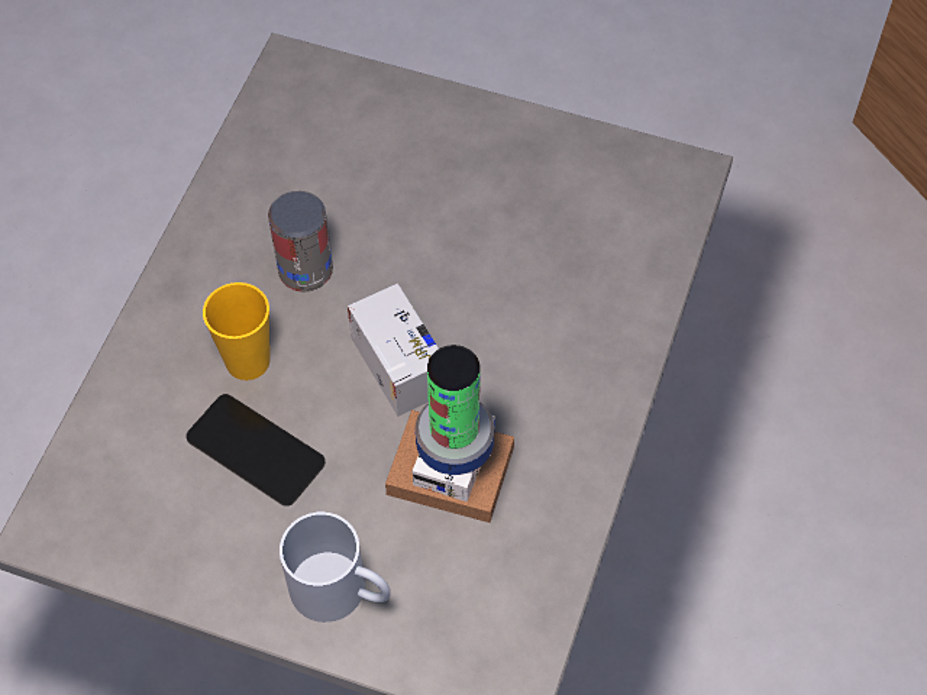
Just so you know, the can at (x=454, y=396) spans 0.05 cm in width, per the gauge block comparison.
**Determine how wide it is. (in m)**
I think there's been a mix-up: it looks like 0.05 m, not 0.05 cm.

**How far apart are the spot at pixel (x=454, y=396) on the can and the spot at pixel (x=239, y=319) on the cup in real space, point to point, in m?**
0.36 m

